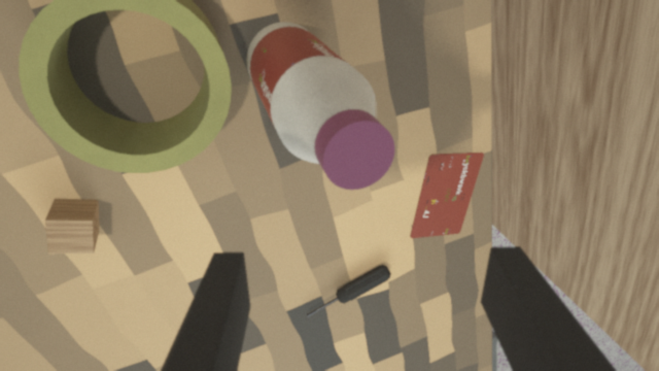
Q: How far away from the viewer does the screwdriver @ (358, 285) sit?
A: Its depth is about 0.399 metres.
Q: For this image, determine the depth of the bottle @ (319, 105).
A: The camera is 0.182 metres from the bottle @ (319, 105).
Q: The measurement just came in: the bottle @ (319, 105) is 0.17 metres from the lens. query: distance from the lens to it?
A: No need to estimate: it's 0.17 metres.
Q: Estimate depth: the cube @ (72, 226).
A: It's 0.257 metres away.
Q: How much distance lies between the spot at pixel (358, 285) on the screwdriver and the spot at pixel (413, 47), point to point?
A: 0.197 metres
